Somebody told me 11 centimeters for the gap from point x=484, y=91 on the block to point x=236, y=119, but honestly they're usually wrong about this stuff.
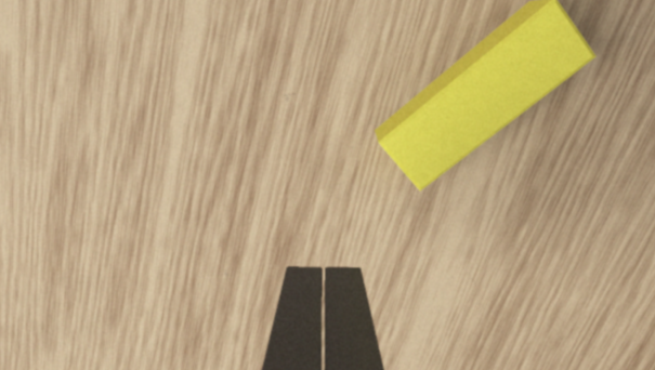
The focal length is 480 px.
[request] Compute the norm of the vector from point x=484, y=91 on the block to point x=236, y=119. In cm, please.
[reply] 8.8 centimeters.
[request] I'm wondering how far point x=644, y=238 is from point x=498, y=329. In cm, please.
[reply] 6.6 centimeters.
